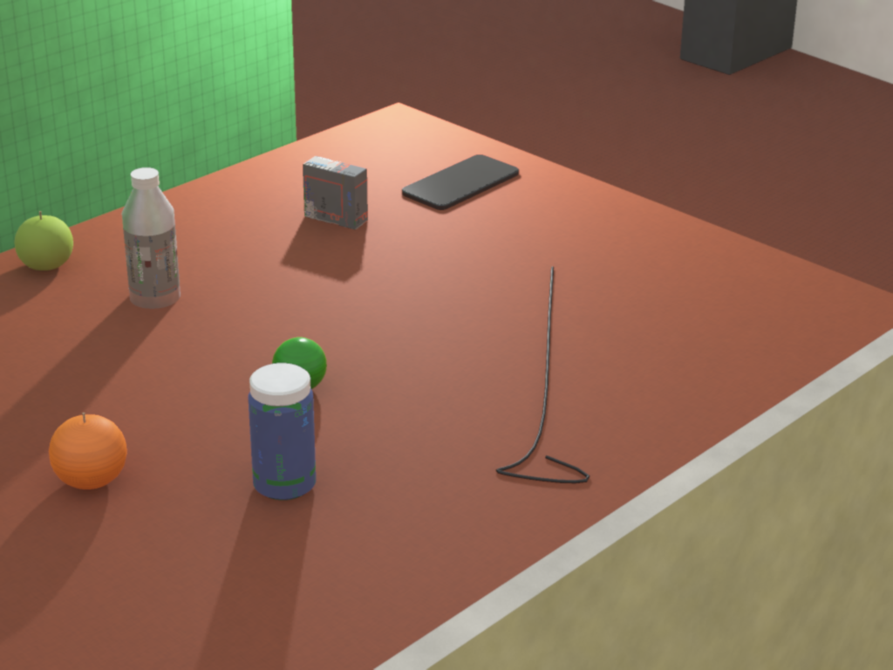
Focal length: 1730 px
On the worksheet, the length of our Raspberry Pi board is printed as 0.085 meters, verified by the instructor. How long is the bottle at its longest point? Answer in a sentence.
It's about 0.16 meters long.

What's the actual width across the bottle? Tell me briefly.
Maybe 0.06 meters.

